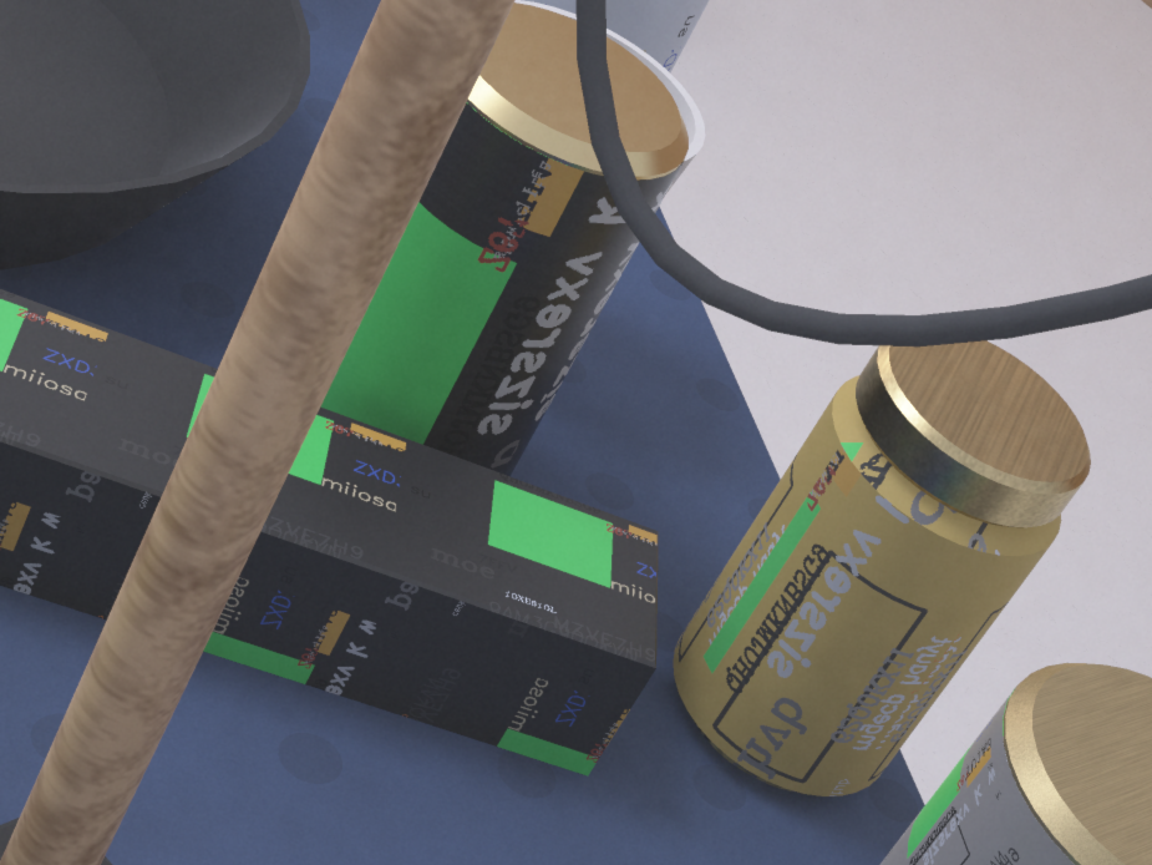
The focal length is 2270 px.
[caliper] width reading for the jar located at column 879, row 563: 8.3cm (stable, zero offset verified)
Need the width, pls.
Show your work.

True size = 8.3 cm, as given
No estimate is needed, so the answer is 8.3 cm.
